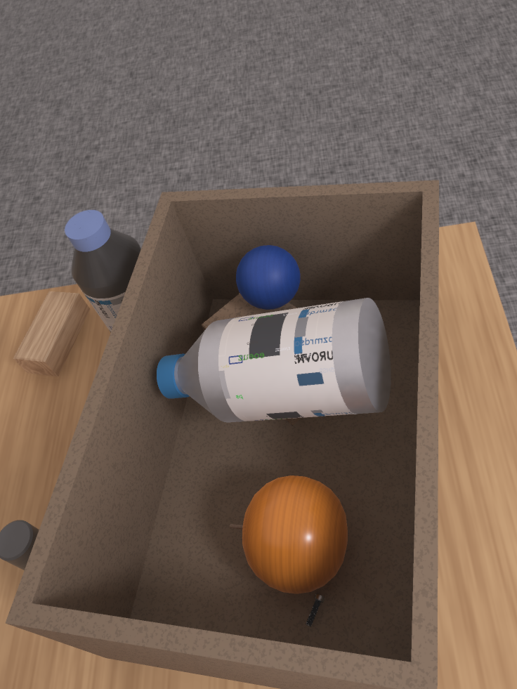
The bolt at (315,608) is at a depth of 37.2 cm.
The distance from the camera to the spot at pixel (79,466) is 33.2 cm.
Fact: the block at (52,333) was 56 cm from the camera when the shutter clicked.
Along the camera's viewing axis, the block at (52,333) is 56 cm out.
